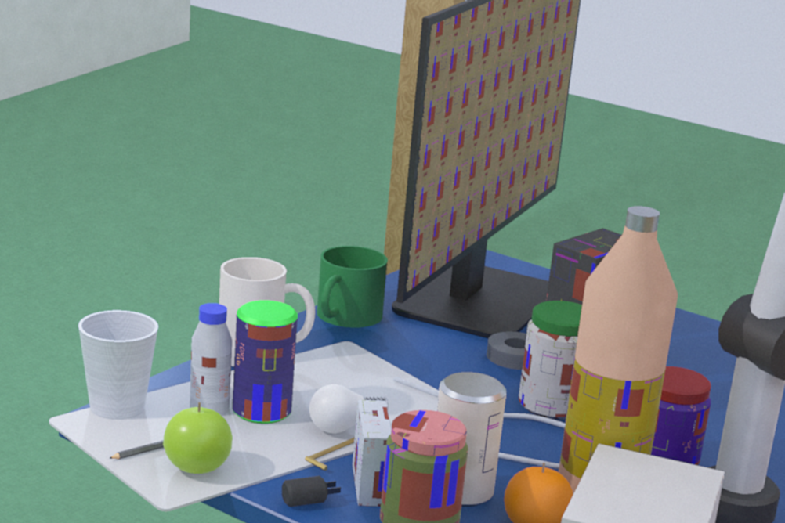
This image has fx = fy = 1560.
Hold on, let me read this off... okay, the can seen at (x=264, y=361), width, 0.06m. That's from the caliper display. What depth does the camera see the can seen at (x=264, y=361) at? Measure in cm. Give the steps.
Real size = 6.0 cm (from the question)
Edge pixels: (234, 360), (294, 363)
Size in the image = √((294 - 234)² + (363 - 360)²) = 60 px
Distance from the camera = focal length · real size / size in the image = 1560 · 6.0 / 60 = 156.0 cm
